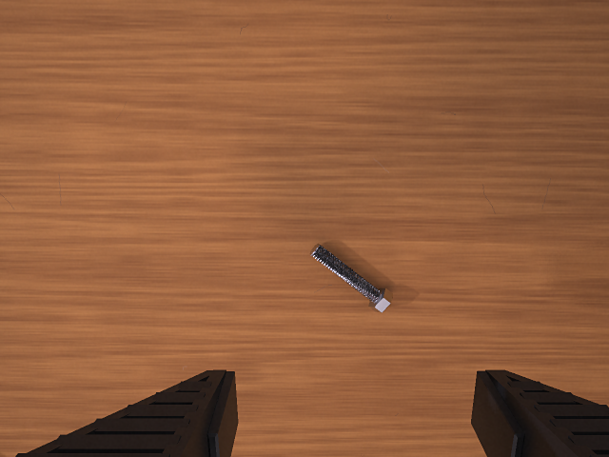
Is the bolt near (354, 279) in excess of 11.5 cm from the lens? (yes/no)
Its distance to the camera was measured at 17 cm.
Yes.
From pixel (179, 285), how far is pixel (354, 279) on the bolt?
Approx. 7 cm.
